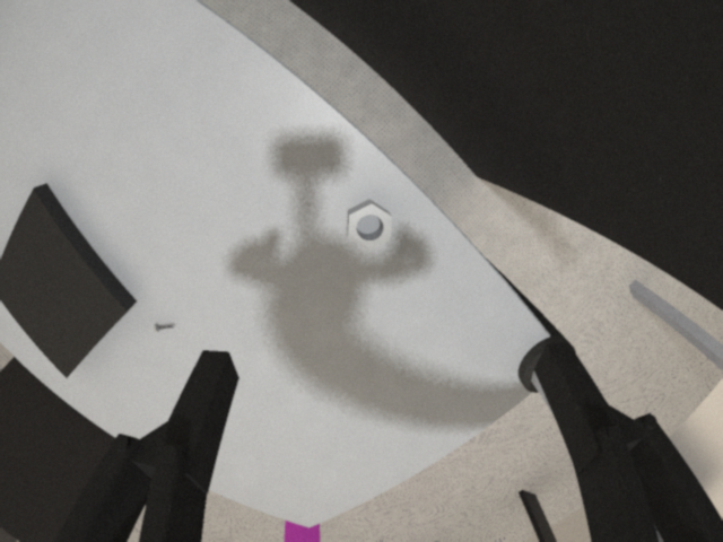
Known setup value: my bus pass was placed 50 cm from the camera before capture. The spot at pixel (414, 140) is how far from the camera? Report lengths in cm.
102.7

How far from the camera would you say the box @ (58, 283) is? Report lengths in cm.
28.6

